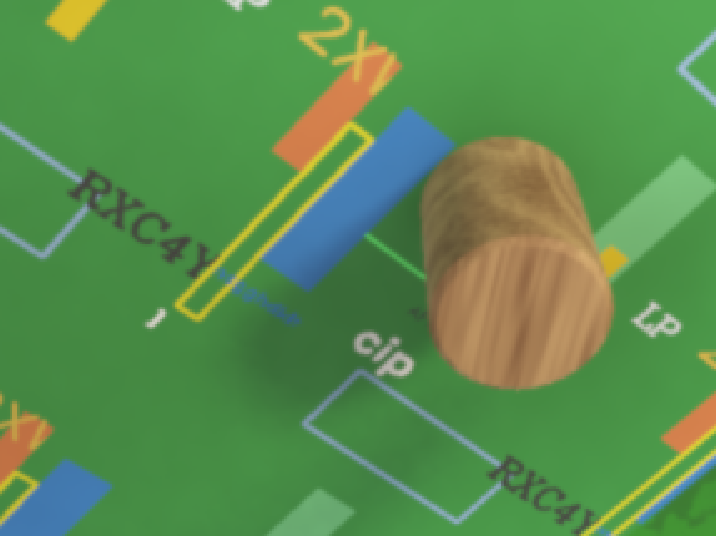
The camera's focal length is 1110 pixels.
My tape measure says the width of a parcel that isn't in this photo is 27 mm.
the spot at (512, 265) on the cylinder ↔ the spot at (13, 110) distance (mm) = 72
